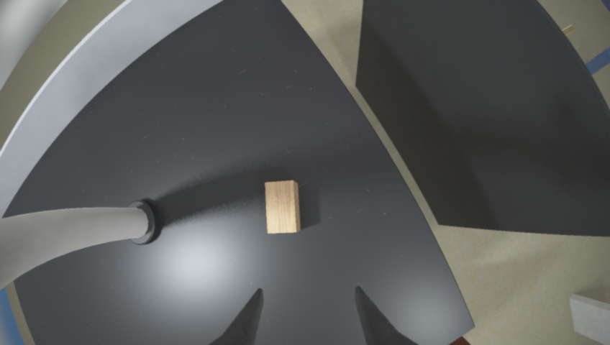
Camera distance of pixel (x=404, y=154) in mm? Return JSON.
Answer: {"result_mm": 1265}
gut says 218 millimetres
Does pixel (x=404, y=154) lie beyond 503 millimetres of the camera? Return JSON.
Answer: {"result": true}
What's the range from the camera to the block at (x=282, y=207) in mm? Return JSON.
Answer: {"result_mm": 387}
